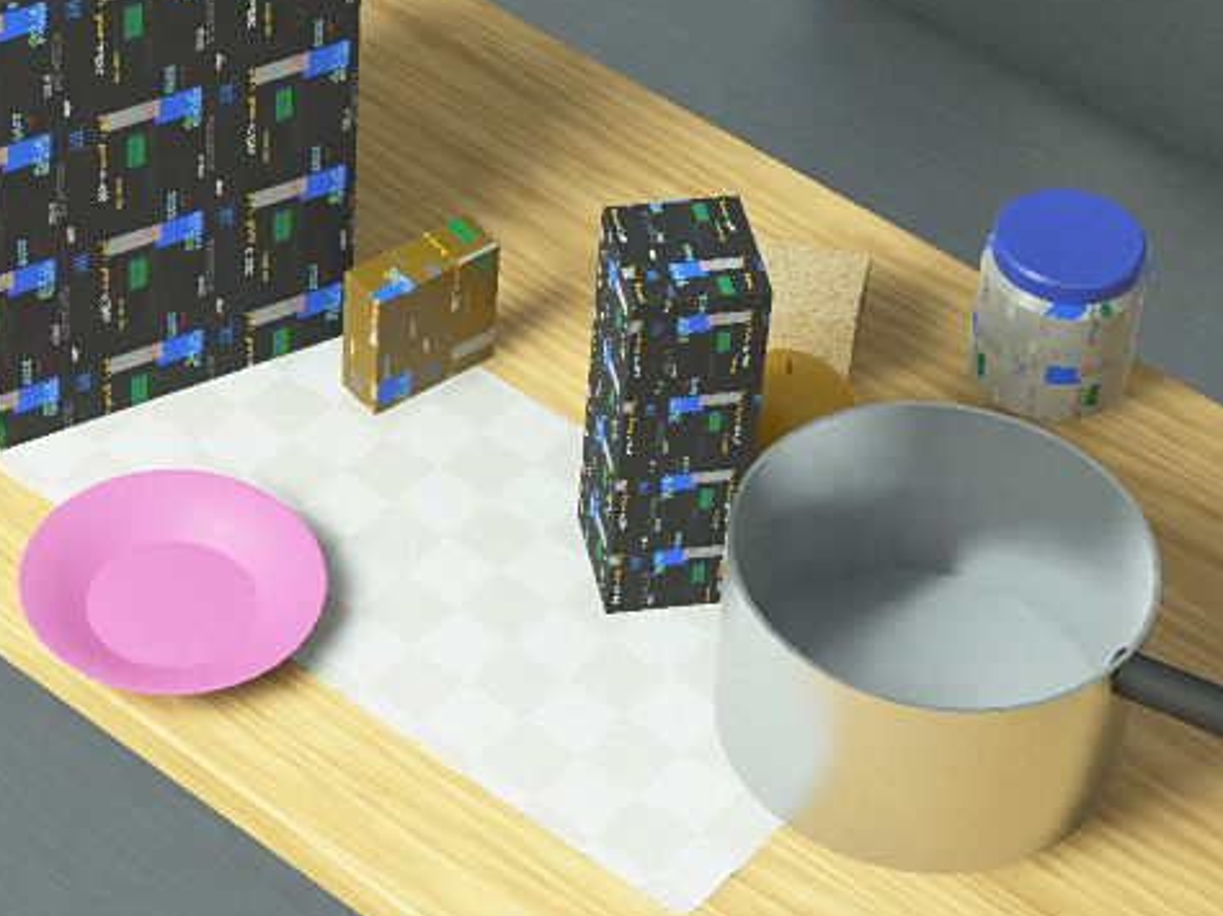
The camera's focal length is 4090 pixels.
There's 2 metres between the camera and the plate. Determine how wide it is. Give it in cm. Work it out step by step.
Depth = 200.0 cm (from the question)
Endpoints: (19, 581), (323, 581)
Apparent size = 323 - 19 = 304 px
True size = depth × apparent size / focal length = 200.0 × 304 / 4090 = 14.9 cm
